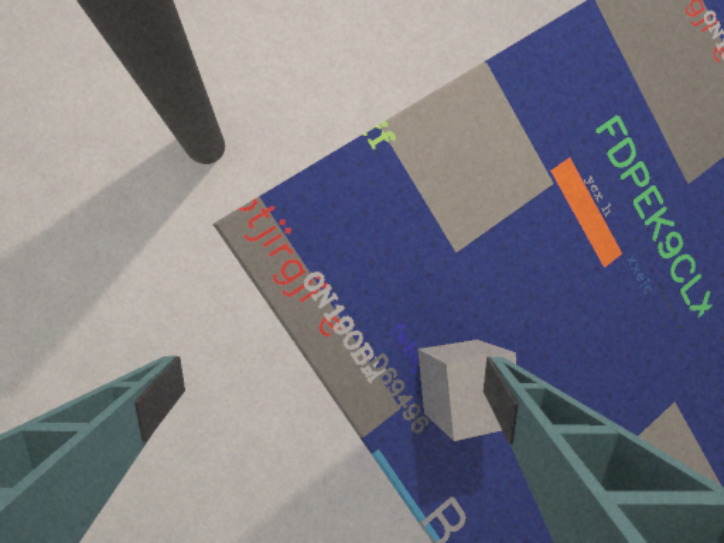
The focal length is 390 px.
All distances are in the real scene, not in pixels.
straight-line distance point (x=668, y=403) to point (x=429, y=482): 170 millimetres
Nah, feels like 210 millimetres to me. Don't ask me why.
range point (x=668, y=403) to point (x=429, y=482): 170 millimetres
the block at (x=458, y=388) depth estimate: 182 millimetres
